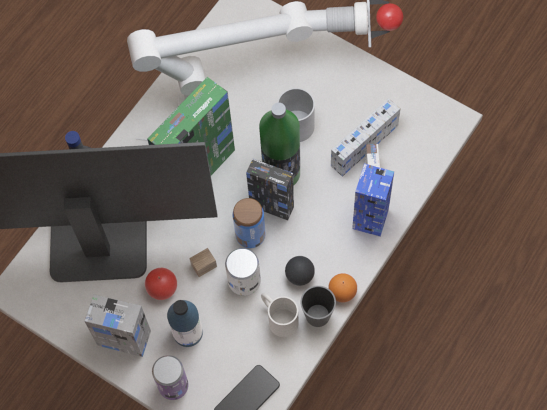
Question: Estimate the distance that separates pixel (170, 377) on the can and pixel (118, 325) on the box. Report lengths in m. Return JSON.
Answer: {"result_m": 0.15}

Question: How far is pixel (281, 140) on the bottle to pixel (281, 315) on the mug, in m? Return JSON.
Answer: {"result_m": 0.39}

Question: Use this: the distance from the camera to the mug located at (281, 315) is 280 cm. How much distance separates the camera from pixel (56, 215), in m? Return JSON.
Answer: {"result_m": 2.7}

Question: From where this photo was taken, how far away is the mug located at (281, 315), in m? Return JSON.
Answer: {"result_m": 2.8}

